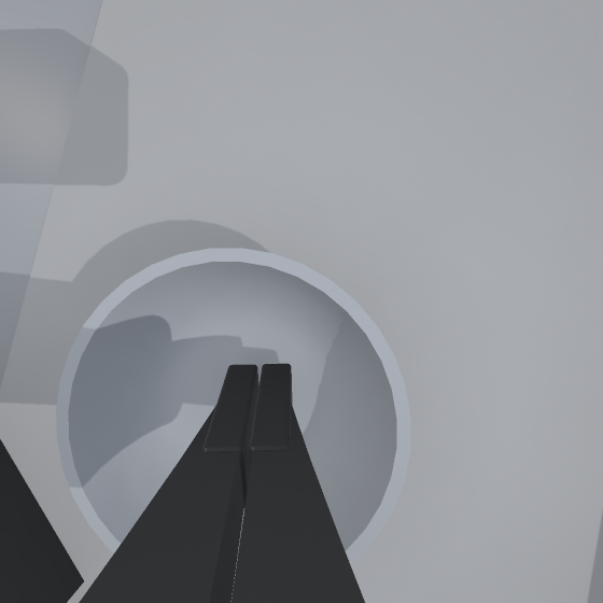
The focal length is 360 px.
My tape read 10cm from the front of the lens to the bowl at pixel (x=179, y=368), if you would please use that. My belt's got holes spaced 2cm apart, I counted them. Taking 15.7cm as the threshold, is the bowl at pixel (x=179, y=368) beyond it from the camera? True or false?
False.
